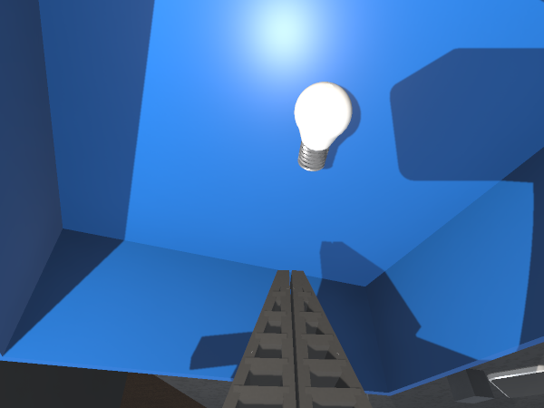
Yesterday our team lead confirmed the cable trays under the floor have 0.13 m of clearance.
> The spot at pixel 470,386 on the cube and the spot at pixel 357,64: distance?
0.45 m
